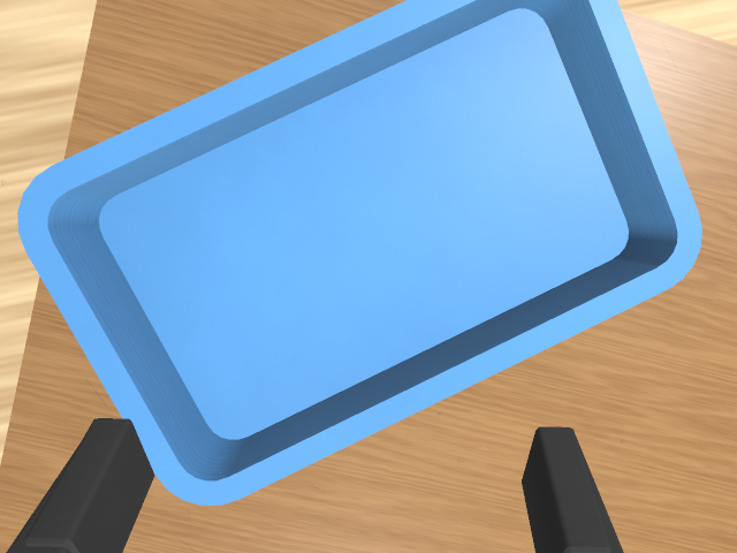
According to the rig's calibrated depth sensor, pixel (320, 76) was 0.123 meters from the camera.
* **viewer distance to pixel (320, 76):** 0.123 meters
